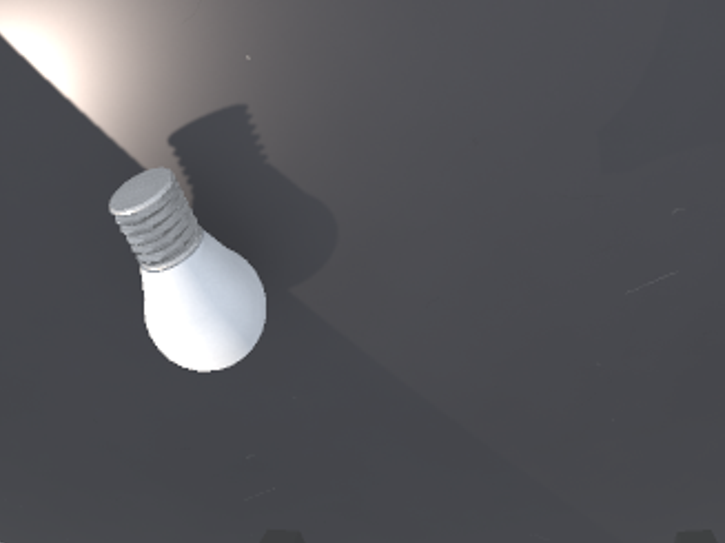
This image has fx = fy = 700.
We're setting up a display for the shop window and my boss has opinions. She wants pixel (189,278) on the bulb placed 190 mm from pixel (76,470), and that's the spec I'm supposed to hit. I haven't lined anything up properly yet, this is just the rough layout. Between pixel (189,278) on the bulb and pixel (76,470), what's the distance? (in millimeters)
Around 143 mm, point to point.
